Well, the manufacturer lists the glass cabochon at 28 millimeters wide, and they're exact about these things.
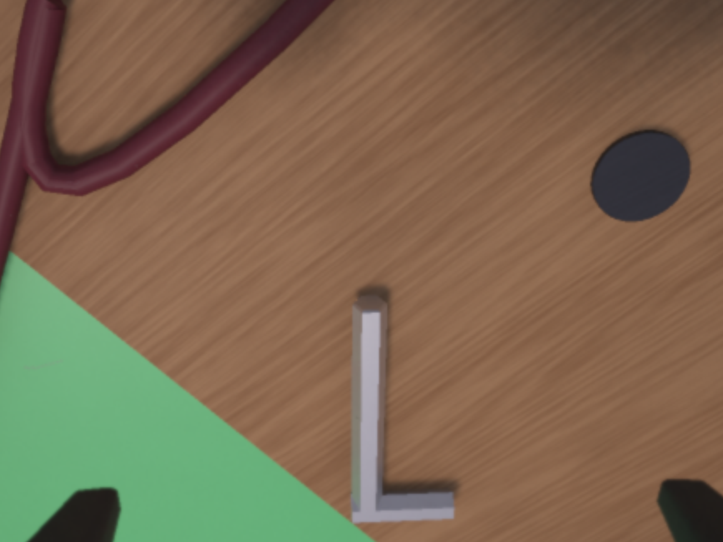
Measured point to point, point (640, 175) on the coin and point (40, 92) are 127 millimeters apart.
